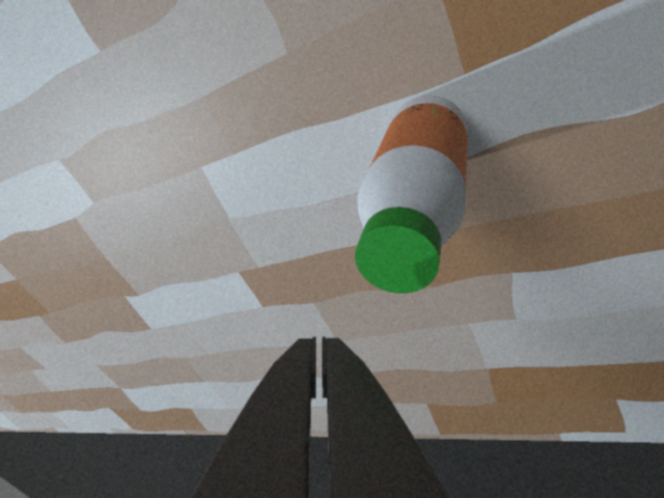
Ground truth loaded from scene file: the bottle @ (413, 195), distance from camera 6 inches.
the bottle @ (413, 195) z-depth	6 inches
